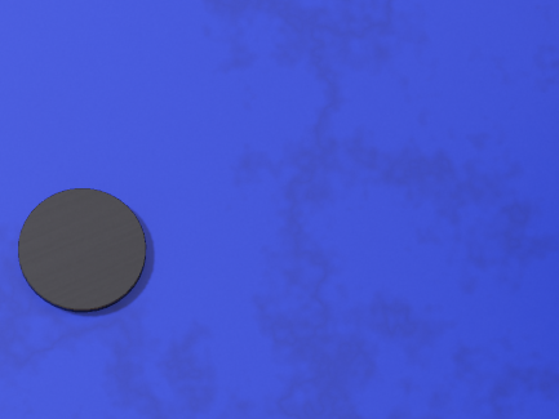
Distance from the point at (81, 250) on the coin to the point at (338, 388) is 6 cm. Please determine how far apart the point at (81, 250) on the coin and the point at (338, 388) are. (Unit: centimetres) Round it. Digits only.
6
